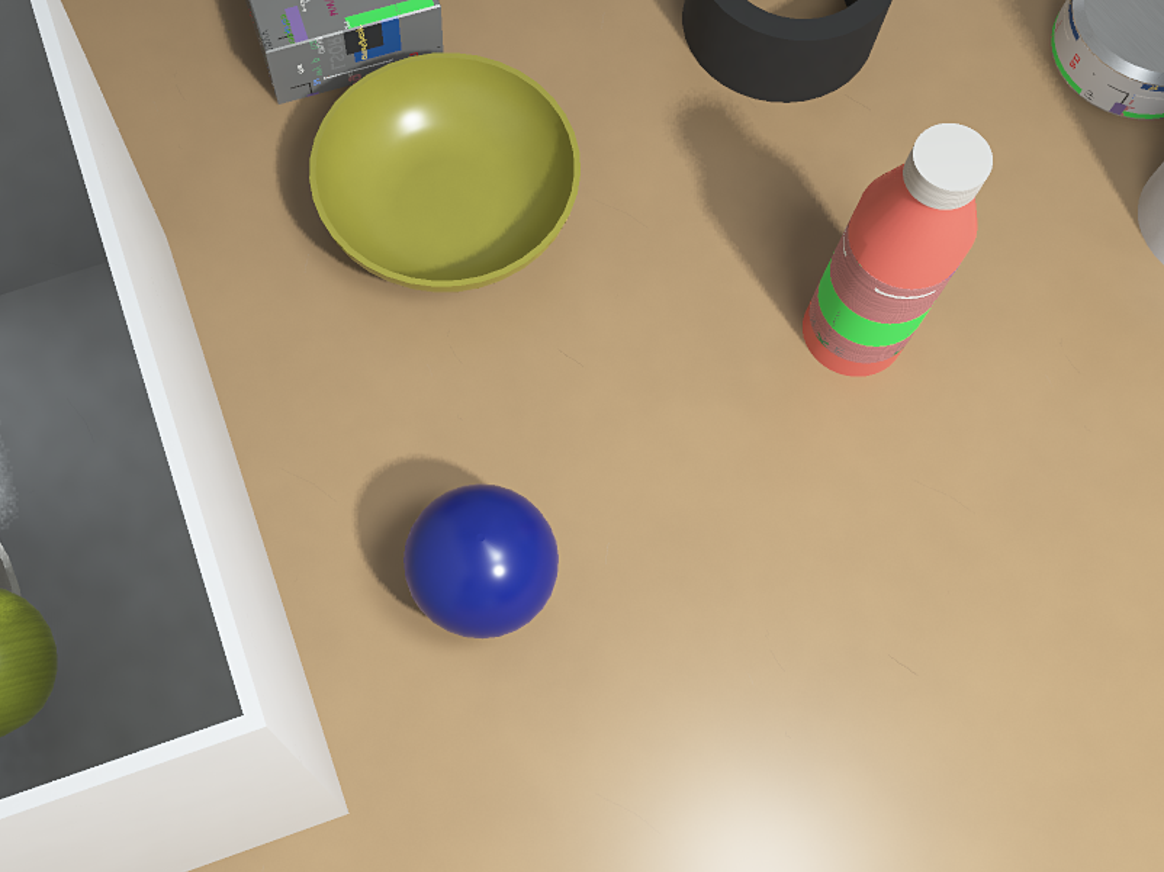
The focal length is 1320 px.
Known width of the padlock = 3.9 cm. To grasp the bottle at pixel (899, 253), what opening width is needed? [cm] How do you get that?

Depth ≈ 54.1 cm
Endpoints: (851, 216), (949, 281)
Apparent size = √((949 - 851)² + (281 - 216)²) = 118 px
Actual size = depth × apparent size / focal length = 54.1 × 118 / 1320 = 4.8 cm
